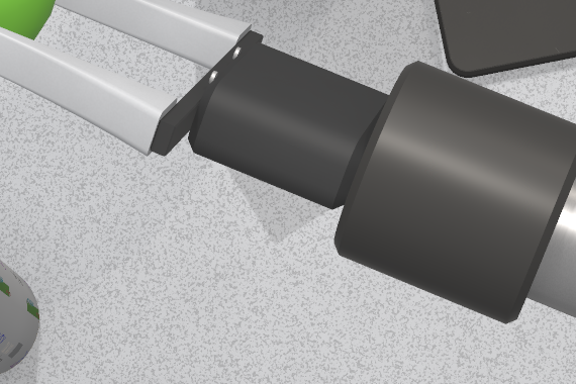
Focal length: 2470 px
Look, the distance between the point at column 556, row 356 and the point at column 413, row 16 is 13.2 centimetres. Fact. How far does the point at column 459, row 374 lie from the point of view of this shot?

86.6 centimetres

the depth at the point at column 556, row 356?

86.5 centimetres

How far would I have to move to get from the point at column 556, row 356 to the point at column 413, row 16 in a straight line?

13.2 centimetres

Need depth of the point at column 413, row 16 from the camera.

88.9 centimetres

